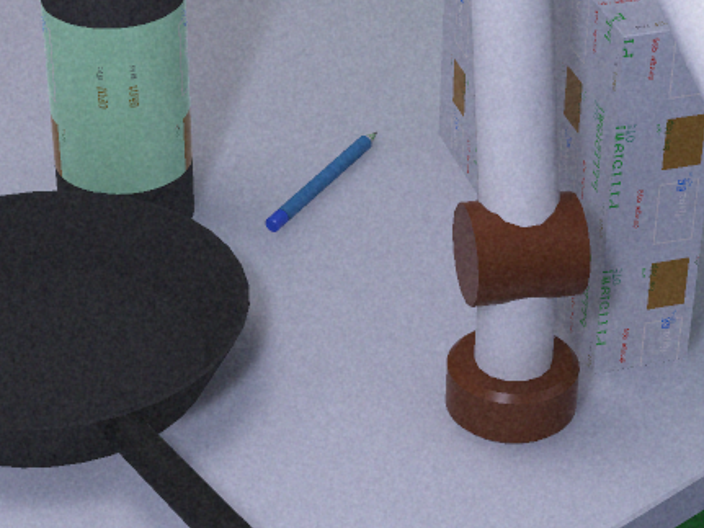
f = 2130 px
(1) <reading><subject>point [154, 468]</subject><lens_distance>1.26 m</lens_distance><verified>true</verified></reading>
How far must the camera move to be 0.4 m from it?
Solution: 0.86 m.
